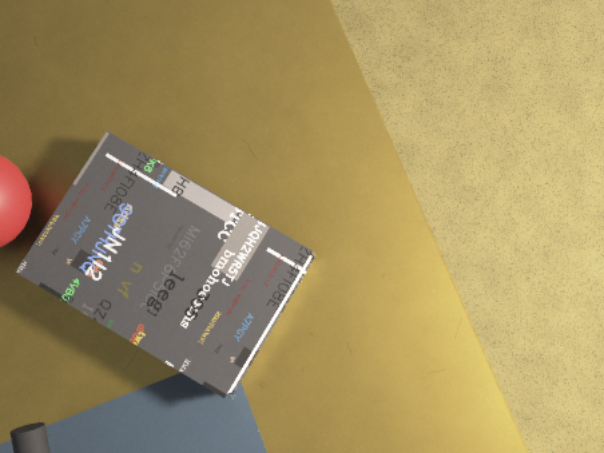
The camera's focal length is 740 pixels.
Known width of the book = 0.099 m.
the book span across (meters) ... 0.099
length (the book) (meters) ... 0.149
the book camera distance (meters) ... 0.441
